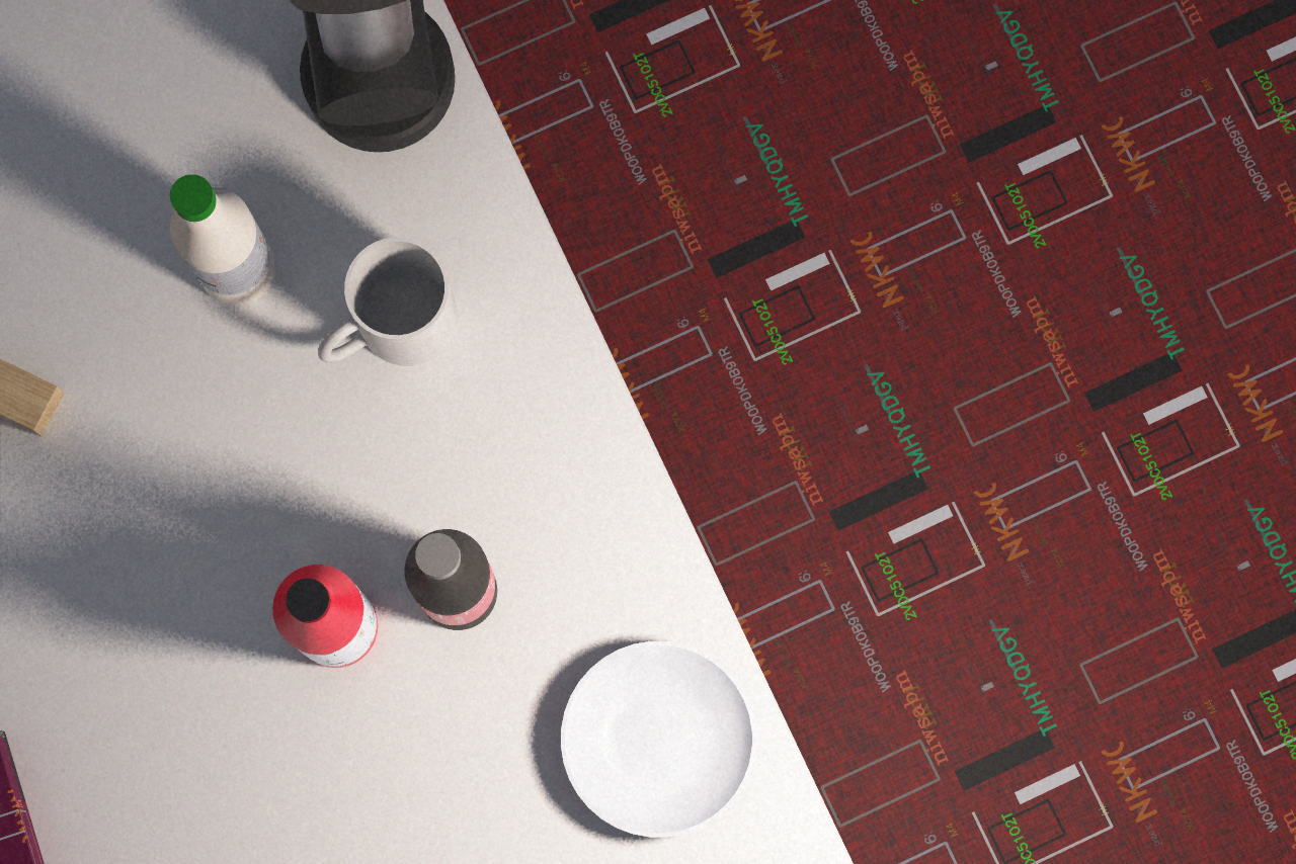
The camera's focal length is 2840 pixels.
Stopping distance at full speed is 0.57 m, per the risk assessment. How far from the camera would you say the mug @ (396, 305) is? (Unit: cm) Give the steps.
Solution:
Physical span ≈ 8.7 cm
Endpoints: (345, 298), (456, 304)
Span in pixels = √((456 - 345)² + (304 - 298)²) = 111 px
Distance = focal length · physical span / span in pixels = 2840 · 8.7 / 111 = 222.6 cm
